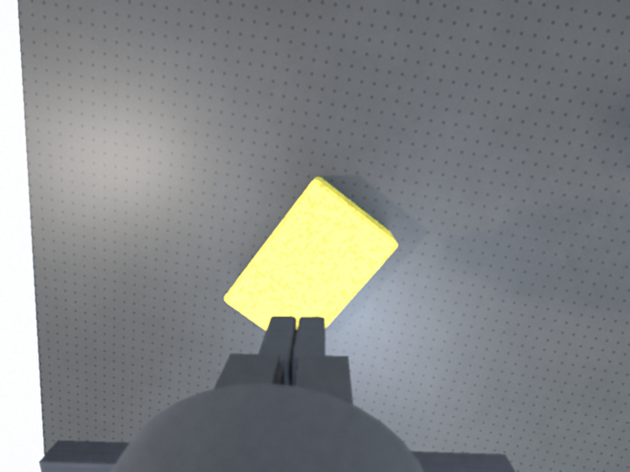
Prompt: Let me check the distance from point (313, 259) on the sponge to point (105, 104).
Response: ~177 millimetres.

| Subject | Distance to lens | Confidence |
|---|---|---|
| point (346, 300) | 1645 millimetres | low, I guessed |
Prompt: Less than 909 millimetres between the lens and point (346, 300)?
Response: Yes.

